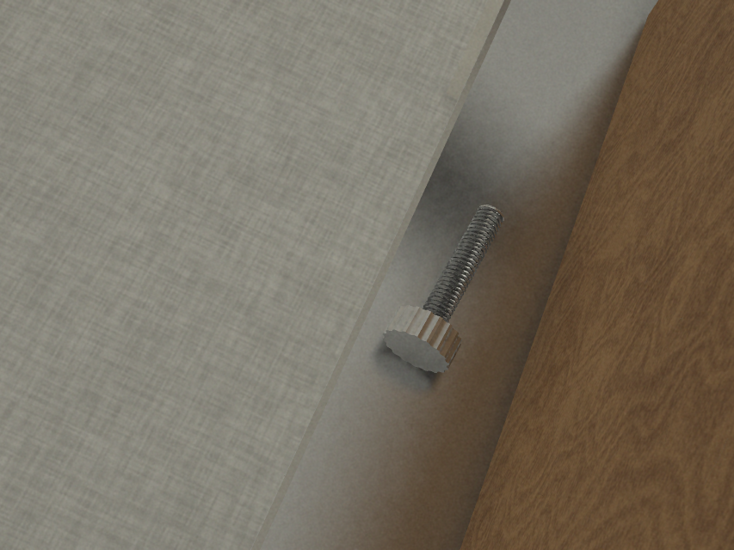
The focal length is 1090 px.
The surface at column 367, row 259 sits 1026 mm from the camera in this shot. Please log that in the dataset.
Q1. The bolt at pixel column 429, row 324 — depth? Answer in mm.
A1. ~270 mm

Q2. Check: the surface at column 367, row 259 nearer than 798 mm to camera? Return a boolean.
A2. false

